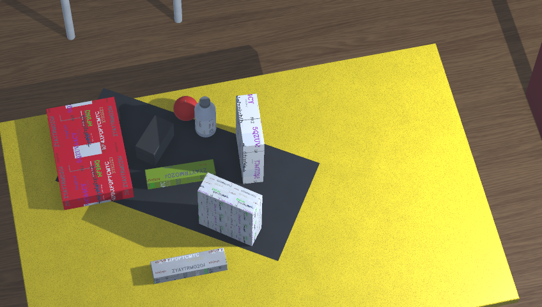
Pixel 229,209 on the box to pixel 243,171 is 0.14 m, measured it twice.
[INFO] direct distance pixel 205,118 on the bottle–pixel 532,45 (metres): 1.25
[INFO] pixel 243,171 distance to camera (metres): 3.05
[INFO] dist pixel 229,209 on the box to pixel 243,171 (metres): 0.14
